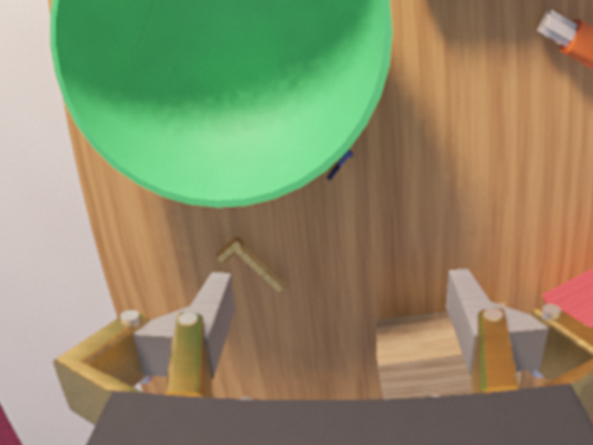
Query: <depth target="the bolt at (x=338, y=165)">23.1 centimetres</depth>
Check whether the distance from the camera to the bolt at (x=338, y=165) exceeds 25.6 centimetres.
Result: nope
